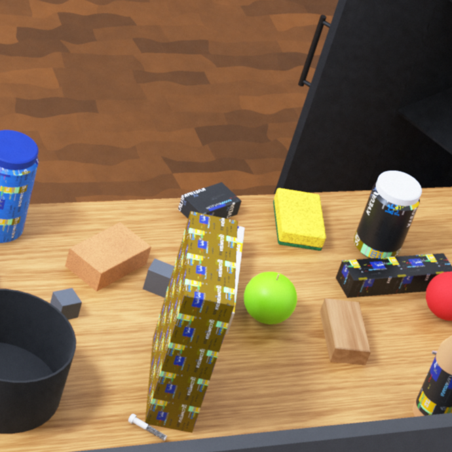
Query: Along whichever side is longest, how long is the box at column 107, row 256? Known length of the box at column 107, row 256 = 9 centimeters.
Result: It's 9 centimeters long.
